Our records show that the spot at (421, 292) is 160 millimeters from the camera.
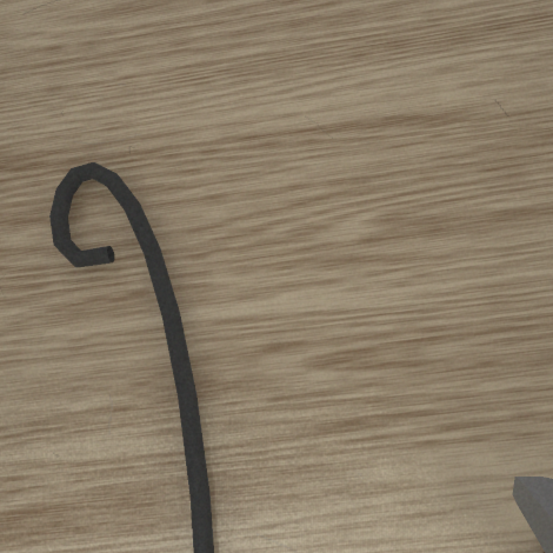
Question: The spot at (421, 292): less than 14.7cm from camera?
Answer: No.

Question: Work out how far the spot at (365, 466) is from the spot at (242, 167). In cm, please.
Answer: 11.4cm.

